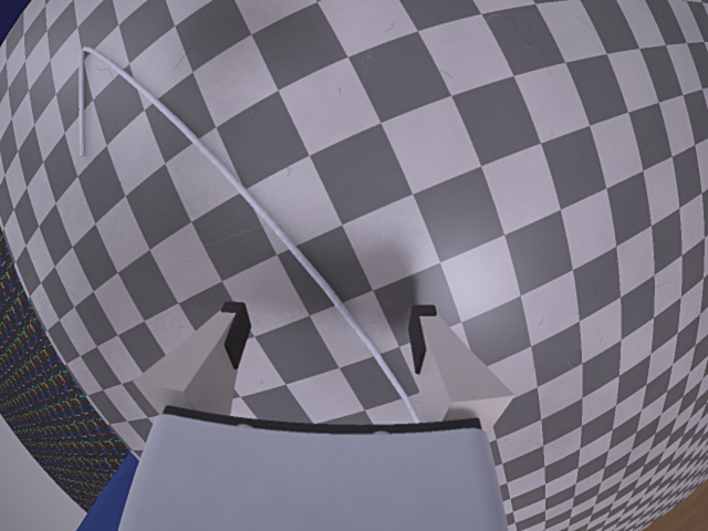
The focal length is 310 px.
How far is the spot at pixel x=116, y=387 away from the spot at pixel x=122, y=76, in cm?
19.8
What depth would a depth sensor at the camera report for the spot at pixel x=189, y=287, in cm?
13.8
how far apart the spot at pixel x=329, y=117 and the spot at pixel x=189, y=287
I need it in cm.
10.1
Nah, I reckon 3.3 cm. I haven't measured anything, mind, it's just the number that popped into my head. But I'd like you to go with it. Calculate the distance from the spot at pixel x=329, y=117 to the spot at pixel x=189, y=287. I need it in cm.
10.1
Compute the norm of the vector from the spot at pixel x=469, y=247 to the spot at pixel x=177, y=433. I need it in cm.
12.3
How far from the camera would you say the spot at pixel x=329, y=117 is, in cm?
11.3
